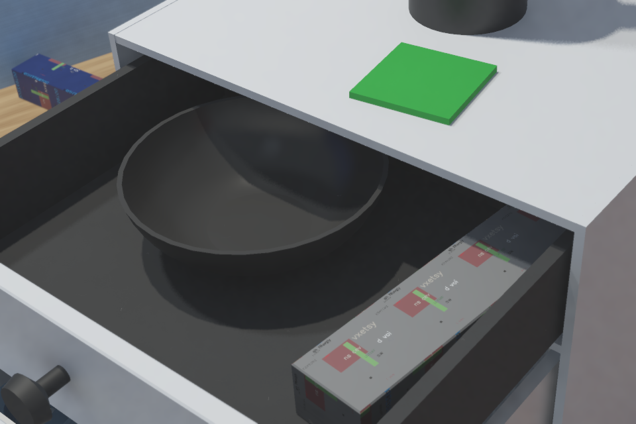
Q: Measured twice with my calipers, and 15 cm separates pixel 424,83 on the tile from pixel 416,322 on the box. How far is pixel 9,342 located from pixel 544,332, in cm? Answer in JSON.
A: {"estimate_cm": 26.7}
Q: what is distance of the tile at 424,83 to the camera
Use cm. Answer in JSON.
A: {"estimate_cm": 60.7}
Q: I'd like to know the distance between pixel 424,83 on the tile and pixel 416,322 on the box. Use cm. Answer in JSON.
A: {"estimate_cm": 15}
